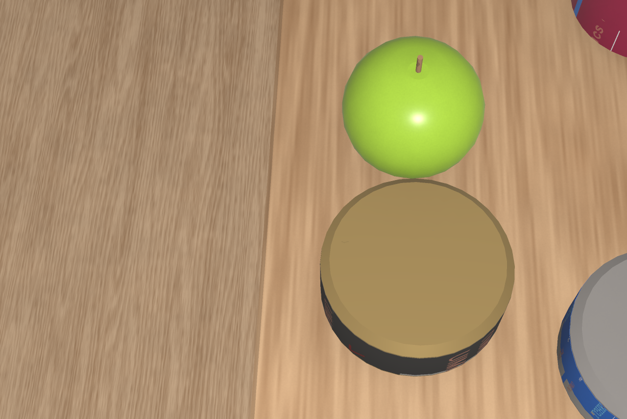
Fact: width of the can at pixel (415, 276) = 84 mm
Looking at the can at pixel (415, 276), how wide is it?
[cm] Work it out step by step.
Real size ≈ 8.4 cm, as given
Answer: 8.4 cm
